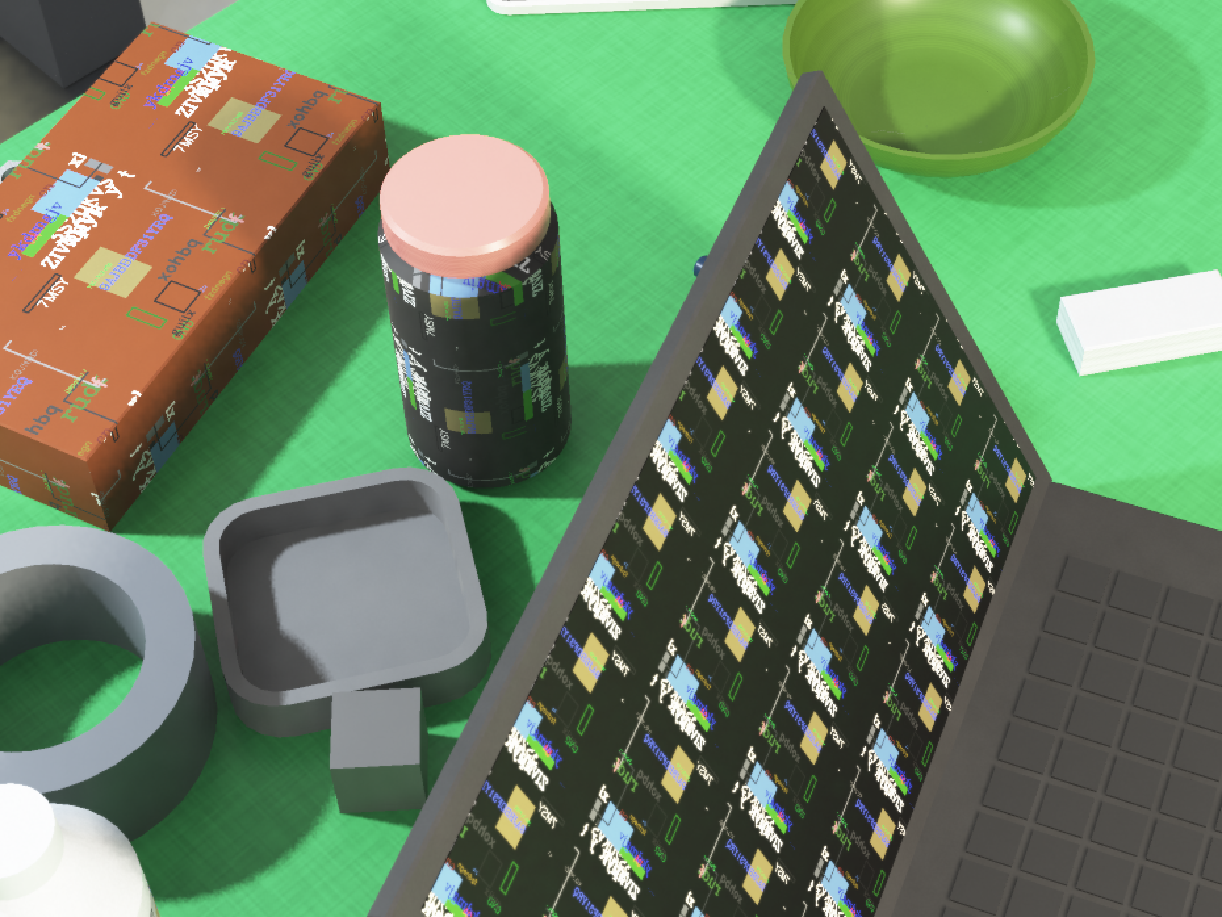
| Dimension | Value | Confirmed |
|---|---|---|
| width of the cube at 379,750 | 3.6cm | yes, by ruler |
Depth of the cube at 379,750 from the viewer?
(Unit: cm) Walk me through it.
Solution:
Real span: about 3.6 cm (as stated)
Edge pixels: (330, 753), (427, 747)
Apparent span = sqrt((427 - 330)^2 + (753 - 747)^2) = 97 px
Focal length: about 2360 px
Depth = focal length * real span / apparent span = 2360 * 3.6 / 97 = 87.6 cm
